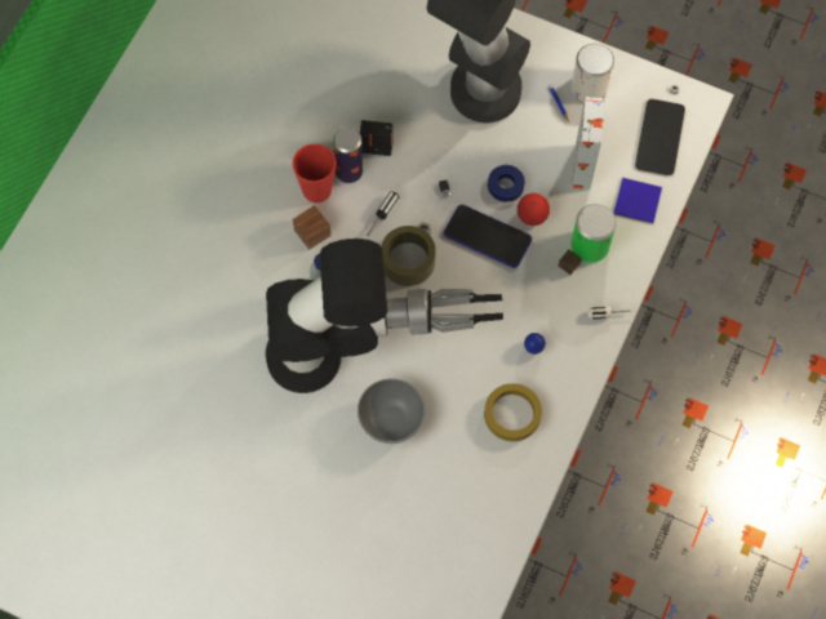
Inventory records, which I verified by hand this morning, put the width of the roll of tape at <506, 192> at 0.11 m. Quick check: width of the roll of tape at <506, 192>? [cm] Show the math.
True size = 11.0 cm (as stated)
No estimate is needed, so the answer is 11.0 cm.
